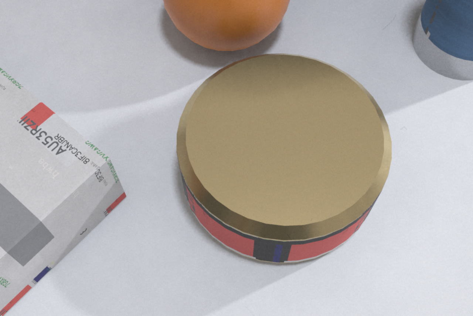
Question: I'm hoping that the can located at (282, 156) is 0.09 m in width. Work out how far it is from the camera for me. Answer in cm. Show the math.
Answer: Actual size ≈ 8.3 cm
Edge pixels: (182, 177), (390, 136)
Size in the image = √((390 − 182)² + (177 − 136)²) = 212 px
Focal length ≈ 540 px
Distance = focal length × actual size / size in the image = 540 × 8.3 / 212 = 21.1 cm
